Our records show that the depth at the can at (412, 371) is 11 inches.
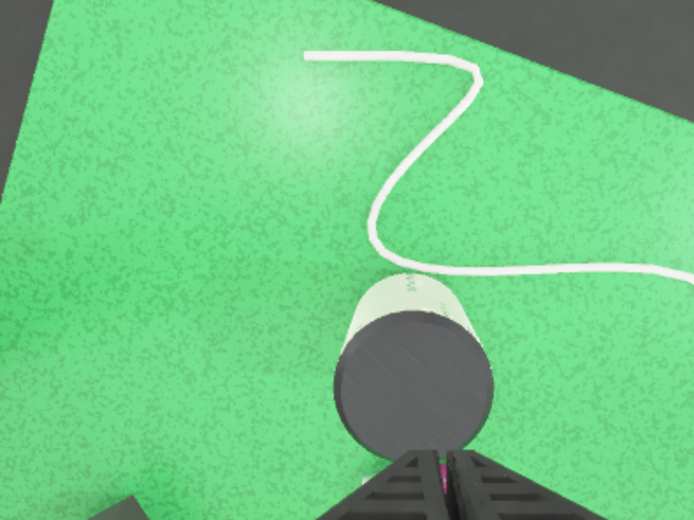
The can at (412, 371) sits 11 inches from the camera.
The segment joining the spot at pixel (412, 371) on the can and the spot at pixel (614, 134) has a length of 10 inches.
